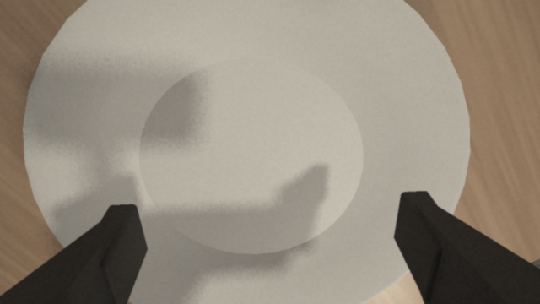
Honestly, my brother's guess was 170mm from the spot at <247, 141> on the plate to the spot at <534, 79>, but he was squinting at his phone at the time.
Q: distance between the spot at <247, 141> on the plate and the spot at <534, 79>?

140mm.

